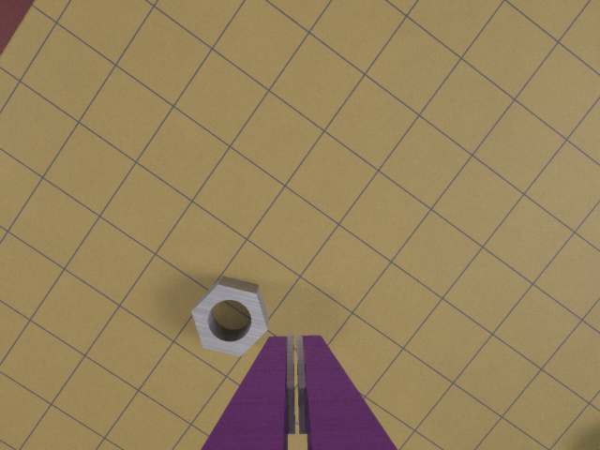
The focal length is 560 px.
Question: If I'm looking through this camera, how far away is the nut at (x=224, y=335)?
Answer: about 33cm

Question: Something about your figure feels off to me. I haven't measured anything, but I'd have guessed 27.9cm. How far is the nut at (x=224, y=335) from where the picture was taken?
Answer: about 33cm

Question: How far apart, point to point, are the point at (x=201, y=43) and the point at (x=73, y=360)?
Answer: about 20.5cm

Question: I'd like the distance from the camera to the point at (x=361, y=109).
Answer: about 32.2cm

